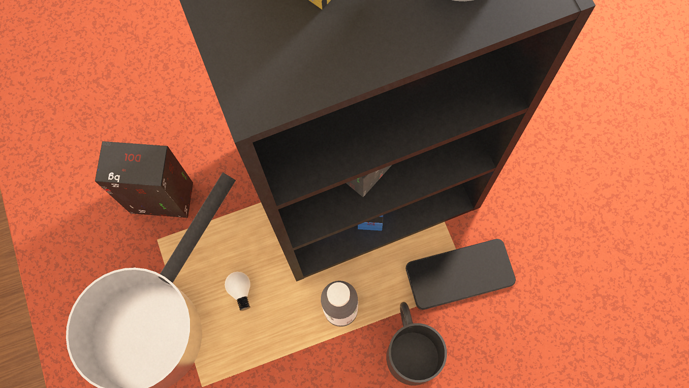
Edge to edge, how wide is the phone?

Around 2.9 in across.

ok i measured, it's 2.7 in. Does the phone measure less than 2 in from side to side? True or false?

false

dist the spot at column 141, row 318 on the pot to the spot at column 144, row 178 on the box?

Straight line: 8.6 in.

